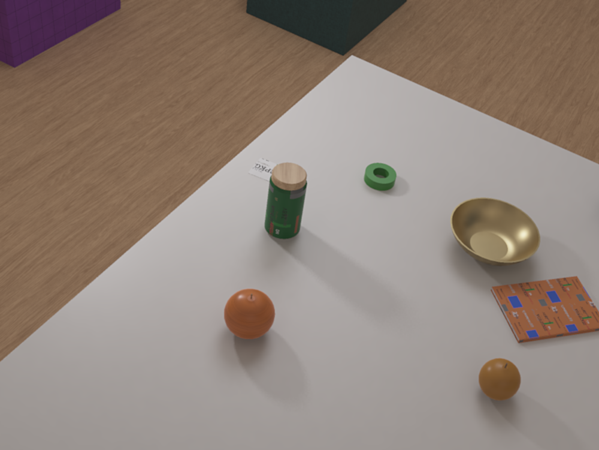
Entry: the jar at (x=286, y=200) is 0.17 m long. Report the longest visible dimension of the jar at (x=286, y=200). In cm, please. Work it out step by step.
Real size = 17.0 cm (given)
Answer: 17.0 cm
